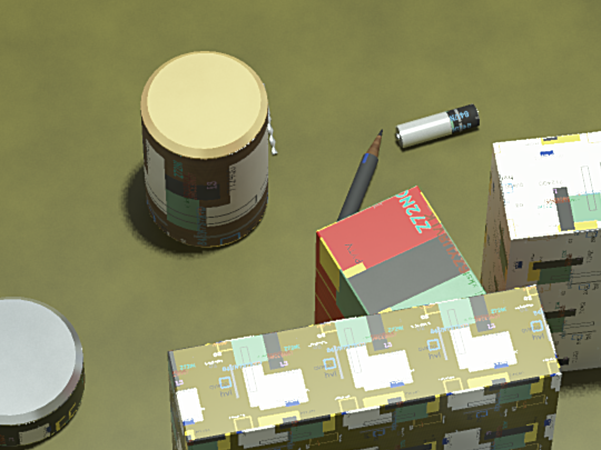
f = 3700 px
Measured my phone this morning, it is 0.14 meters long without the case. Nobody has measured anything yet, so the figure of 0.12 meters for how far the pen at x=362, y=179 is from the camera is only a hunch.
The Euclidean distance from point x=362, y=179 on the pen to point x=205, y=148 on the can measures 0.14 meters.
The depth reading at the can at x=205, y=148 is 2.13 meters.
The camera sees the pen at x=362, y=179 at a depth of 2.24 meters.
